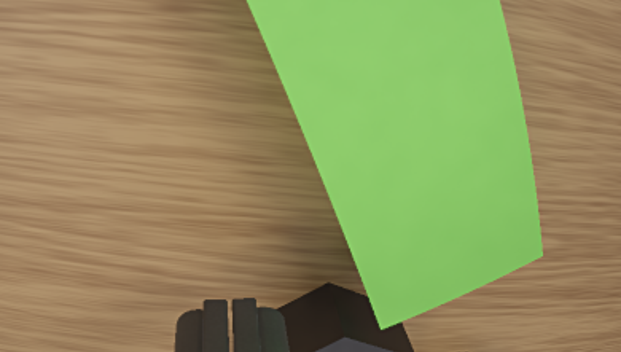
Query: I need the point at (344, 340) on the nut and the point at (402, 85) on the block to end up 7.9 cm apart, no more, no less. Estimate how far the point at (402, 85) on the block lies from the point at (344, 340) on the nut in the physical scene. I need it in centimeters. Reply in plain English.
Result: That's roughly 6.1 cm.
